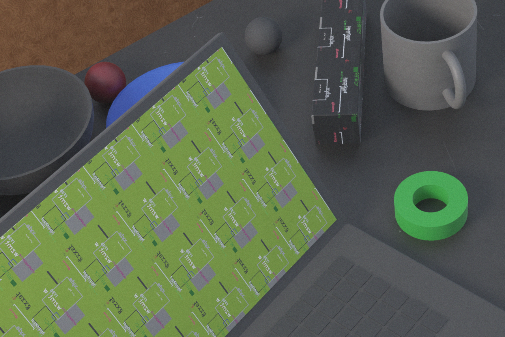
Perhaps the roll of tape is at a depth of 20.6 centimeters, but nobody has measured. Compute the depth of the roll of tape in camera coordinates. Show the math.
Physical size ≈ 6.3 cm
Edges: (394, 205), (467, 205)
Size in pixels = 467 - 394 = 73 px
Focal length ≈ 1030 px
Depth = focal length * physical size / size in pixels = 1030 * 6.3 / 73 = 88.9 cm
